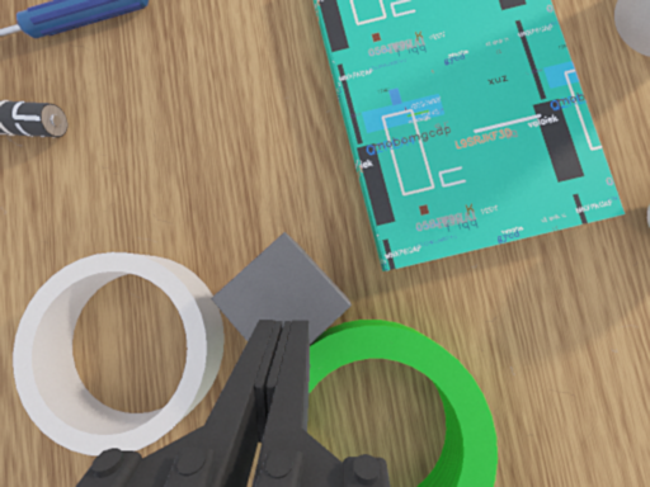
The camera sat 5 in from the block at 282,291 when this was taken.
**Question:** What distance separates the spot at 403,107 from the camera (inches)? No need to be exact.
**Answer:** 6 in

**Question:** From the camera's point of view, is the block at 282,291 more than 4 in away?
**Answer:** Yep

